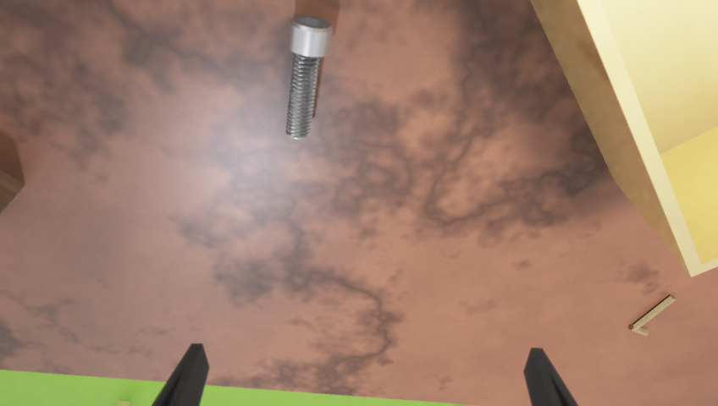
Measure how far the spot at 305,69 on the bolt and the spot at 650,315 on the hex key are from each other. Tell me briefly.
~11.1 inches
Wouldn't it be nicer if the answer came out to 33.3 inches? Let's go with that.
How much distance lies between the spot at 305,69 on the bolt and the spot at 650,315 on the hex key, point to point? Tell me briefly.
The distance is about 11.1 inches.
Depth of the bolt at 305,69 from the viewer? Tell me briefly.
The camera is 8.4 inches from the bolt at 305,69.
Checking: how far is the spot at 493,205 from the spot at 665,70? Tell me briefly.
It's about 4.1 inches.
